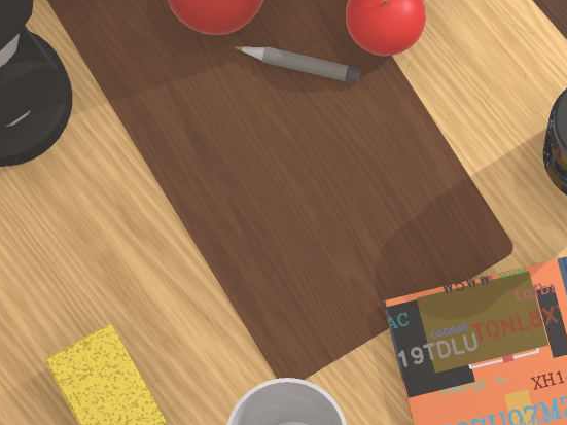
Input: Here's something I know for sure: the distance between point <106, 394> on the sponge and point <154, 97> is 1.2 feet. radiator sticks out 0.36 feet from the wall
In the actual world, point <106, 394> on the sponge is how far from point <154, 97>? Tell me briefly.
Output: From what you told me, 1.2 feet.
